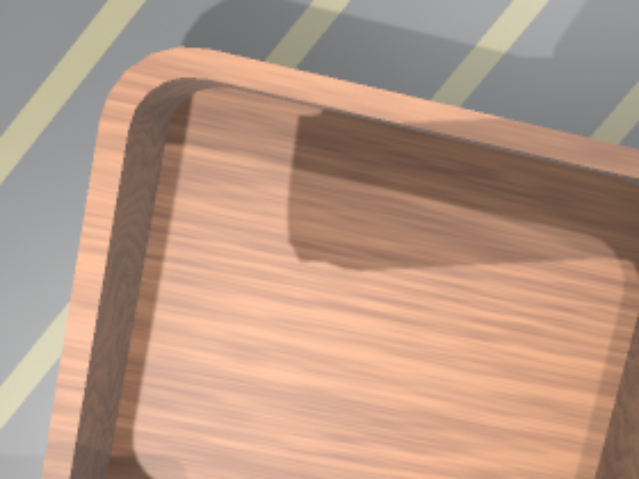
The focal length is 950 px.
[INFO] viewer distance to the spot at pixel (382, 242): 0.282 metres
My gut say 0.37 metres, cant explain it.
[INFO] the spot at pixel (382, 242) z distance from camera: 0.282 metres
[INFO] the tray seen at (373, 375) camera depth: 0.286 metres
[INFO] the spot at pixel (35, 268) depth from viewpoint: 0.291 metres
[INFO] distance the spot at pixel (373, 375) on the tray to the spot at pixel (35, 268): 0.104 metres
